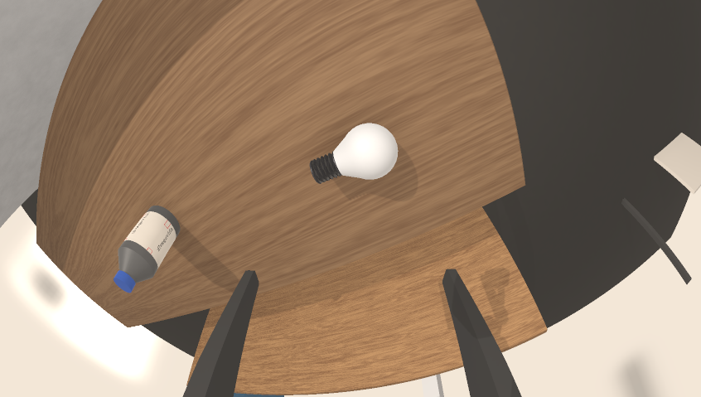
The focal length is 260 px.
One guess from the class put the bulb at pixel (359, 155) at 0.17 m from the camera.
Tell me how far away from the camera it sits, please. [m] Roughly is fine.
approximately 0.22 m
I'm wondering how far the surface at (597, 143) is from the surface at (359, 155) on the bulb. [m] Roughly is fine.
approximately 1.98 m
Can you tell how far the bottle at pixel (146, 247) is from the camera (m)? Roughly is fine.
approximately 0.26 m
